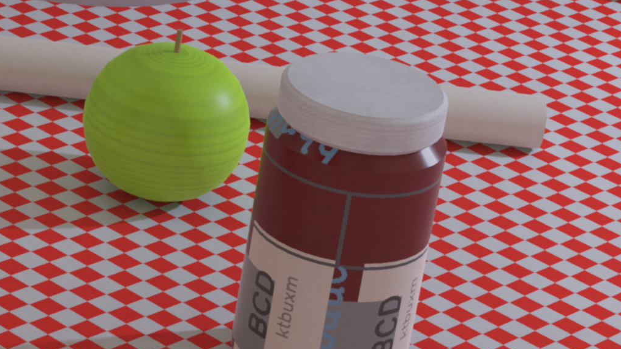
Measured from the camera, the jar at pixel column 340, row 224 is 107.4 cm away.
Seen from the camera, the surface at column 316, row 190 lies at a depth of 107.1 cm.
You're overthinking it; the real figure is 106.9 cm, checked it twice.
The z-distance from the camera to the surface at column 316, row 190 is 106.9 cm.
